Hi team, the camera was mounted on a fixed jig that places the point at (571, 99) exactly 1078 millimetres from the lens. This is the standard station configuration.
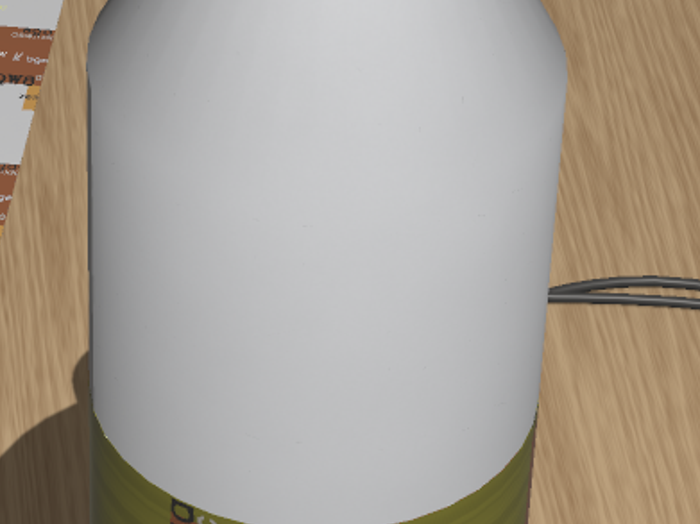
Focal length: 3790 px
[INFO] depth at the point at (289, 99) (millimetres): 656
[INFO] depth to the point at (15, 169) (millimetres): 1043
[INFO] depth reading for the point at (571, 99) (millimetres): 1078
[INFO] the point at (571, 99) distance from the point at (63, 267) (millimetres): 162
